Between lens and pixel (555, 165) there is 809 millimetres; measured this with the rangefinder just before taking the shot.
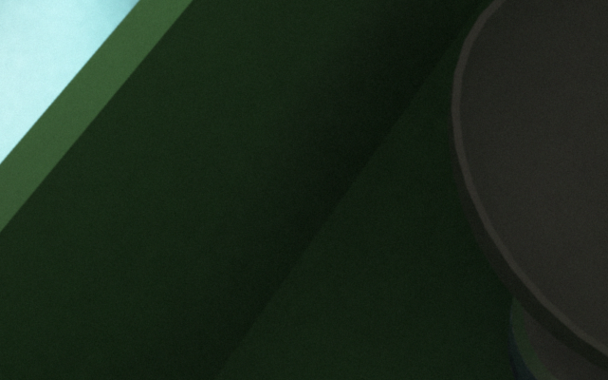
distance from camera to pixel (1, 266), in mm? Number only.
582

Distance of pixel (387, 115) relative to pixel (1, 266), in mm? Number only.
365

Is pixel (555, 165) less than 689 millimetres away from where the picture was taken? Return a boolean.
false

